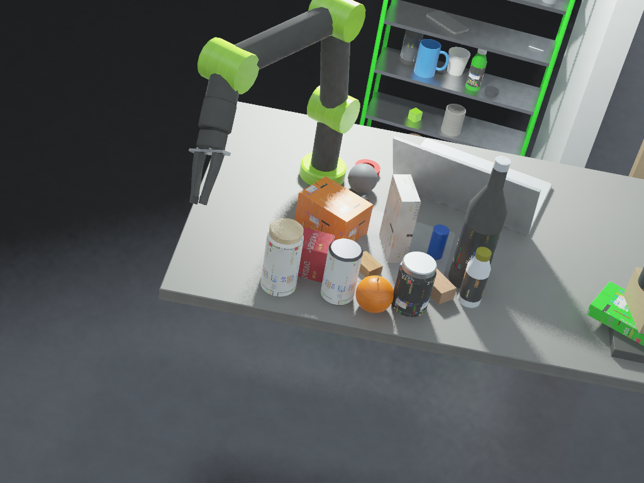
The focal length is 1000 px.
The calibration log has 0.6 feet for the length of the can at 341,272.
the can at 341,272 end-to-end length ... 0.6 feet.
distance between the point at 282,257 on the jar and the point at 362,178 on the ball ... 1.8 feet.
